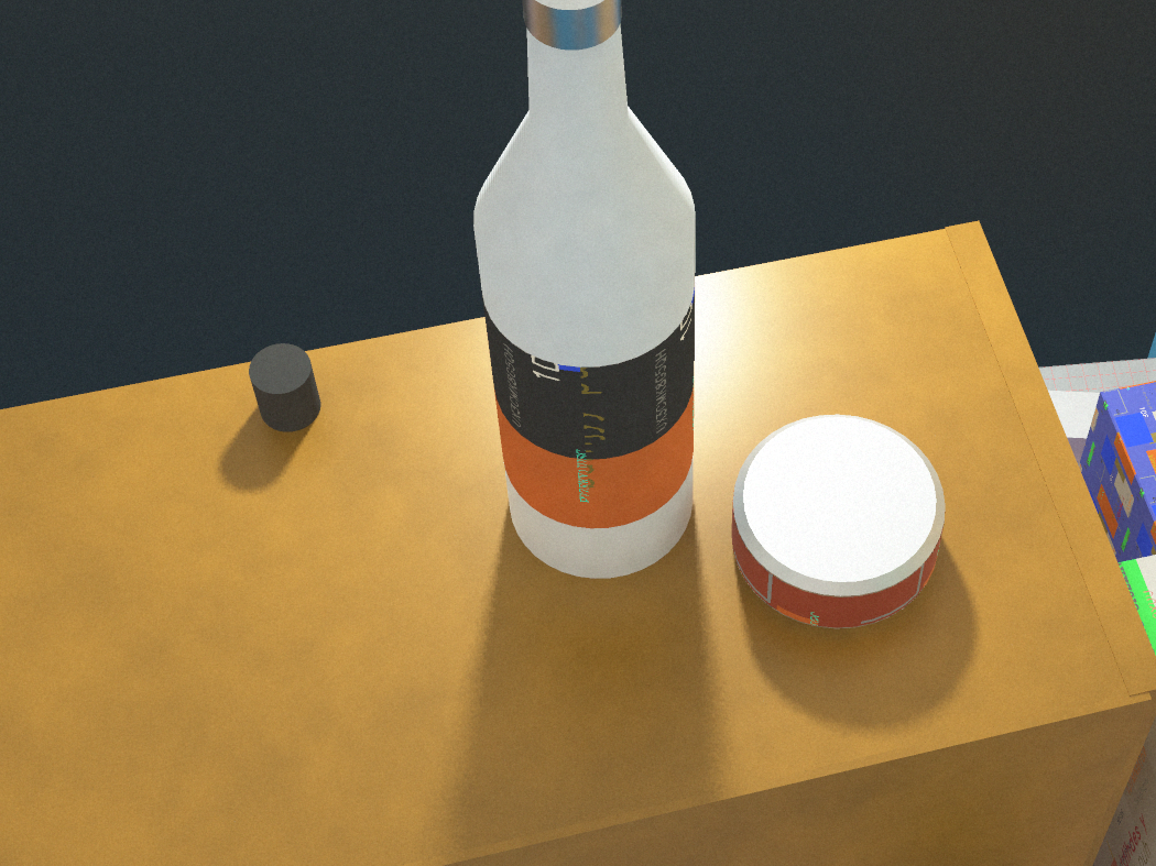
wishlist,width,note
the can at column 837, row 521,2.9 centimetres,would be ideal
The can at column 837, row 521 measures 8.3 centimetres across.
